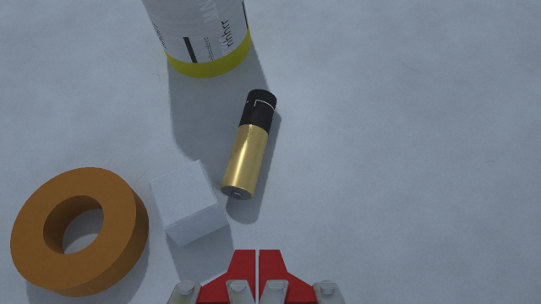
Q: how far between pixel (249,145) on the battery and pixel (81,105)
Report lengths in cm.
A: ~12.8 cm
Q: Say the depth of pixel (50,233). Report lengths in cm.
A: ~22.3 cm
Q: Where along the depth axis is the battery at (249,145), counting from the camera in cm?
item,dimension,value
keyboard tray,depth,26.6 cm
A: ~23.2 cm
